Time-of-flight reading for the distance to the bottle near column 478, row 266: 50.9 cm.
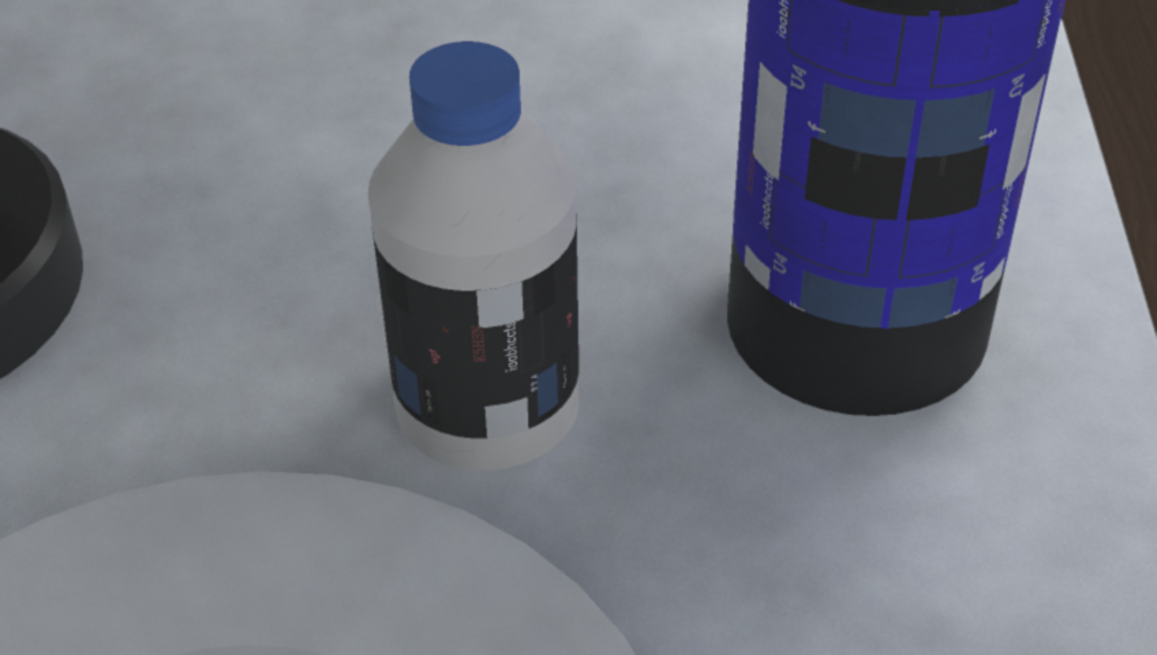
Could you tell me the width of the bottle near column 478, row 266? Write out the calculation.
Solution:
Depth = 50.9 cm (from the question)
Edge pixels: (376, 259), (575, 252)
Apparent size = sqrt((575 - 376)^2 + (259 - 252)^2) = 199 px
Focal length: about 1730 px
True size = depth * apparent size / focal length = 50.9 * 199 / 1730 = 5.9 cm
